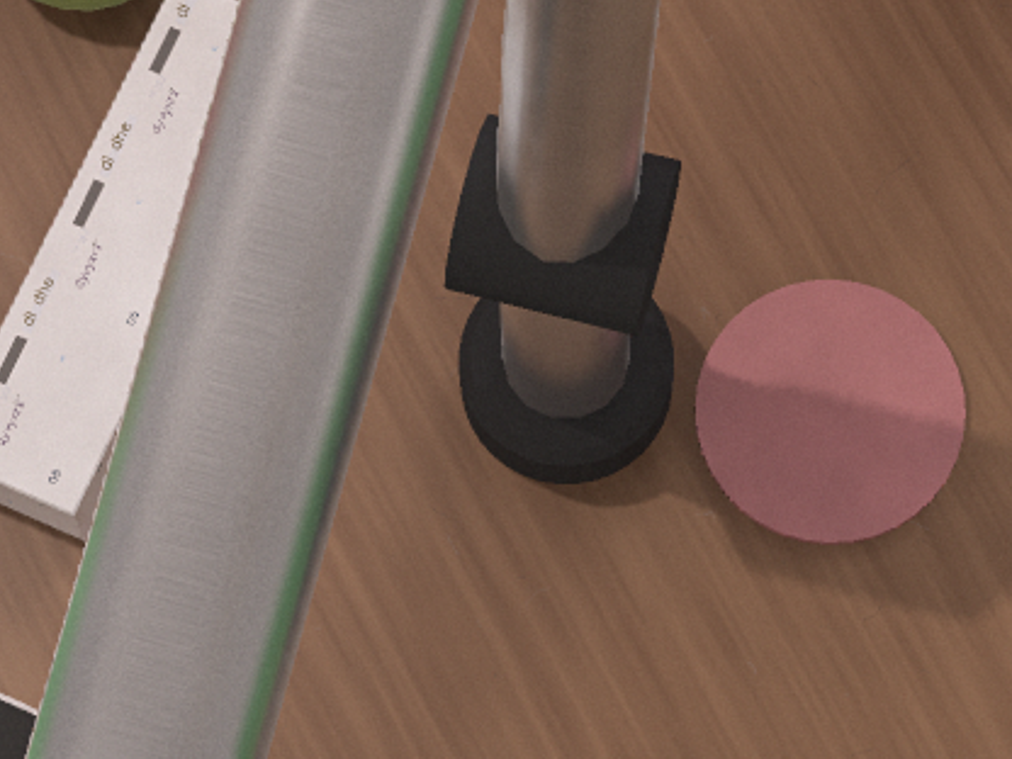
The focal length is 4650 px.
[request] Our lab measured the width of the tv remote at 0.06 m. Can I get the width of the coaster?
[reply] 0.09 m.
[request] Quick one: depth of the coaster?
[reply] 1.53 m.
